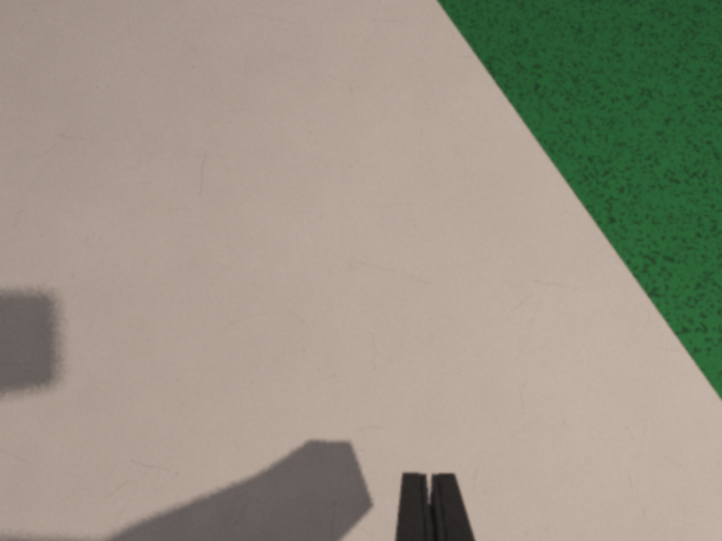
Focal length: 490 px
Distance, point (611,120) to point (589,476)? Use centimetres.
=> Close to 120 centimetres.
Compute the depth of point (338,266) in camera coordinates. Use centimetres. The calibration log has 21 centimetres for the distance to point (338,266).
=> It's 21 centimetres away.
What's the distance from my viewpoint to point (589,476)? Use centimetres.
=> The camera is 16 centimetres from point (589,476).
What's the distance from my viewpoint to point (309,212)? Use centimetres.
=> The depth is 22 centimetres.
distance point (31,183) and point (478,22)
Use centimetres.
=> It comes to 145 centimetres.
